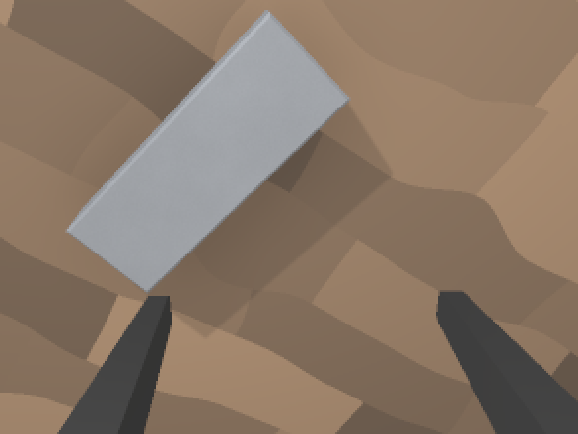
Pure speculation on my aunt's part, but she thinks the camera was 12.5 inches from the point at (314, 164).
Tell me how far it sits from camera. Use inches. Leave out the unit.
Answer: 8.6
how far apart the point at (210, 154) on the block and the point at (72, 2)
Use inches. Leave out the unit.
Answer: 3
